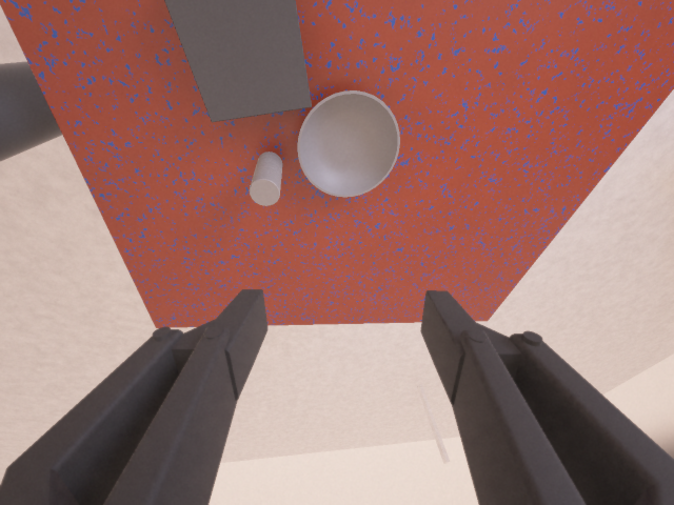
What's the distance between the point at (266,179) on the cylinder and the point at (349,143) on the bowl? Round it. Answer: About 0.13 m
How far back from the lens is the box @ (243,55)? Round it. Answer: About 0.25 m
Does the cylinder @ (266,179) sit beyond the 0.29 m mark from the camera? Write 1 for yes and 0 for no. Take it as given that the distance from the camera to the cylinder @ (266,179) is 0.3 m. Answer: 1
